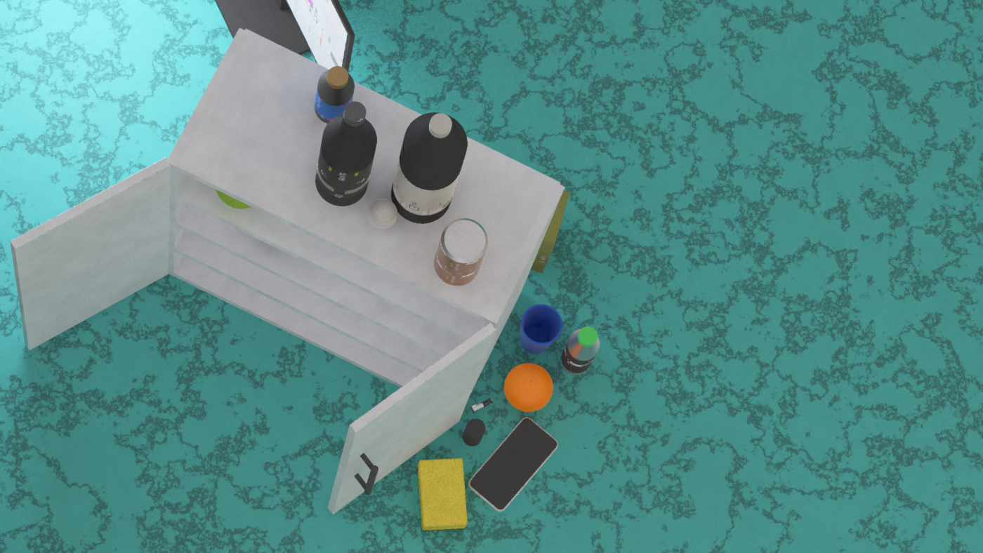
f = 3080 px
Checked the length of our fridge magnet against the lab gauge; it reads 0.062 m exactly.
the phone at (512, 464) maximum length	0.15 m
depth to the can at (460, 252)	4.31 m
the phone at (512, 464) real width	0.07 m
